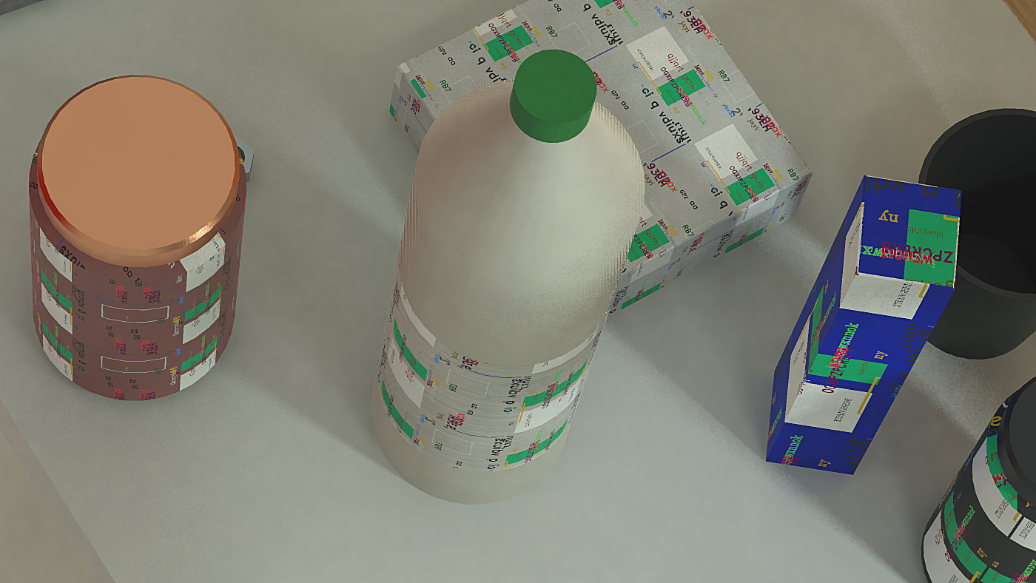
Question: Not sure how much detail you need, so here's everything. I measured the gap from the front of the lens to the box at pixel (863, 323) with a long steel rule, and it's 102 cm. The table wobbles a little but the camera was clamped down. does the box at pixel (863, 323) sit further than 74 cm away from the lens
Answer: yes

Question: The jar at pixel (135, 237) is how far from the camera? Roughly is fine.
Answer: 101 cm

